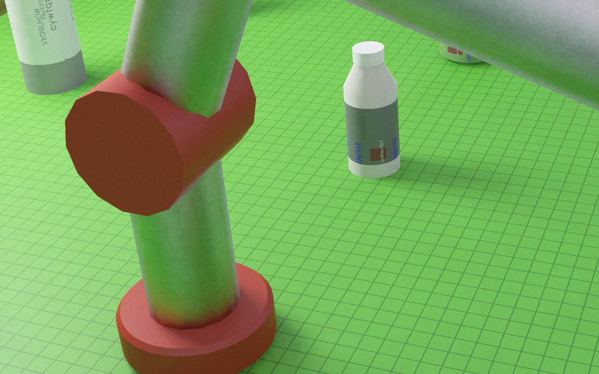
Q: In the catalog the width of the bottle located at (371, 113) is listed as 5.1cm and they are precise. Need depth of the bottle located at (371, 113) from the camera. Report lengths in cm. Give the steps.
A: Actual size = 5.1 cm (your figure)
Endpoints: (345, 111), (397, 108)
Apparent size = √((397 − 345)² + (111 − 108)²) = 52 px
Focal length ≈ 1020 px
Depth = focal length × actual size ÷ apparent size = 1020 × 5.1 ÷ 52 = 100.0 cm
